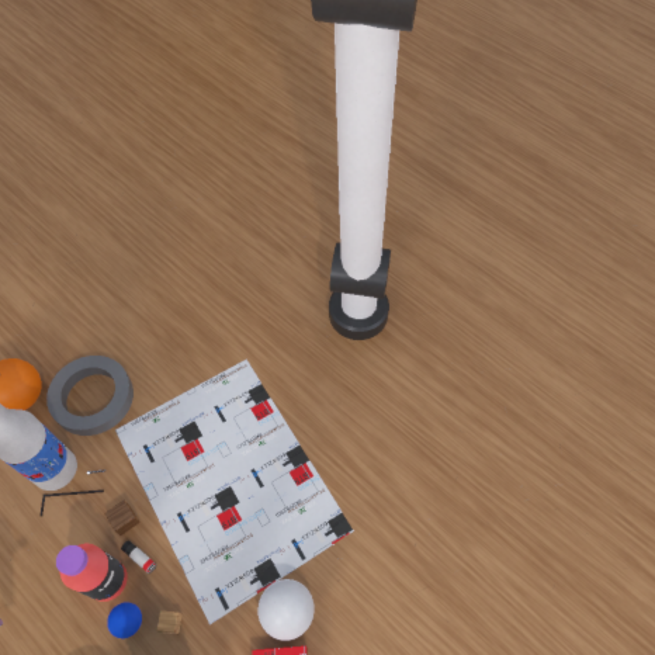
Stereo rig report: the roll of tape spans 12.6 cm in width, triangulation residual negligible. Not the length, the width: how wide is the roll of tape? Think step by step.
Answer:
Physical span ≈ 12.6 cm (from the question)
There's nothing to calculate: the width is 12.6 cm.
